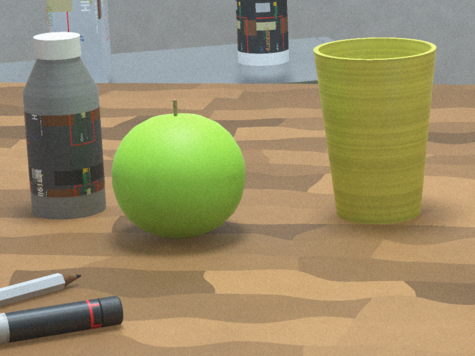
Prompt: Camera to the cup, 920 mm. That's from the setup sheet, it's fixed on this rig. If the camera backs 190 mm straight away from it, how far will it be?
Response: 1110 mm

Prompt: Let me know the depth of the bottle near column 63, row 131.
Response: roughly 950 mm

